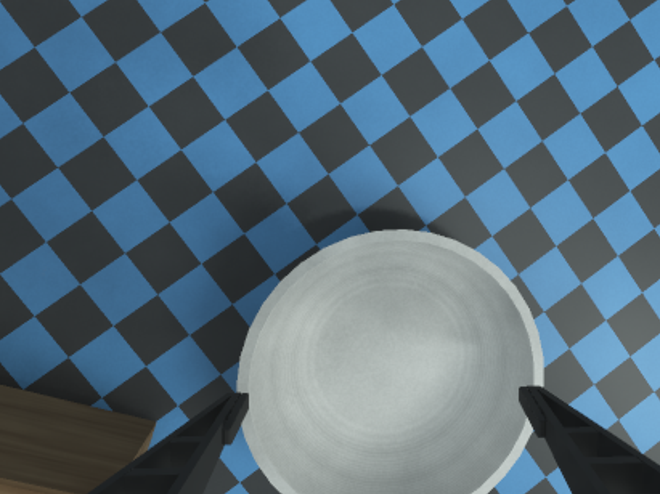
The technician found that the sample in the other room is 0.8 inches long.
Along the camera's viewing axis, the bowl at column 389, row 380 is 6.7 inches out.
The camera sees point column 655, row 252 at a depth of 6.5 inches.
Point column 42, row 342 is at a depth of 6.7 inches.
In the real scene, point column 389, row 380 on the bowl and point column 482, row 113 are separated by 3.6 inches, point to point.
